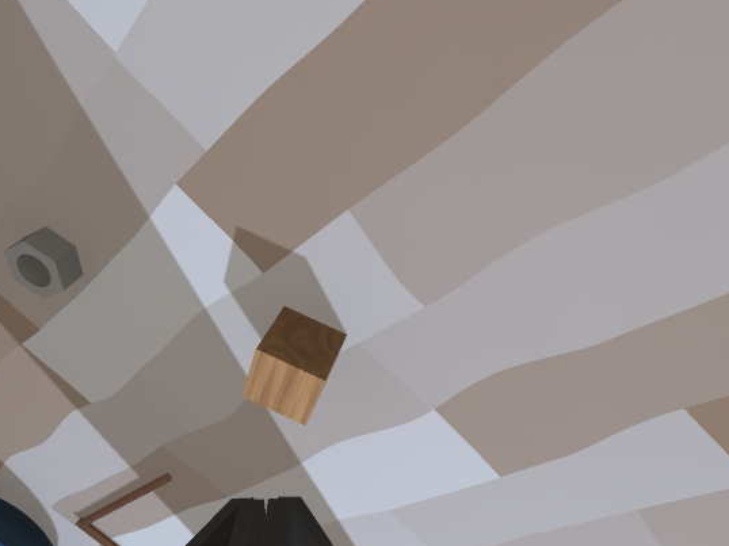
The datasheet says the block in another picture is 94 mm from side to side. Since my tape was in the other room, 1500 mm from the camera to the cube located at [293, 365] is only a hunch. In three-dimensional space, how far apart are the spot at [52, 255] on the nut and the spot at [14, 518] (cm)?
Close to 18 cm.

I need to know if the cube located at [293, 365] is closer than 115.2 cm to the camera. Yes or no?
yes

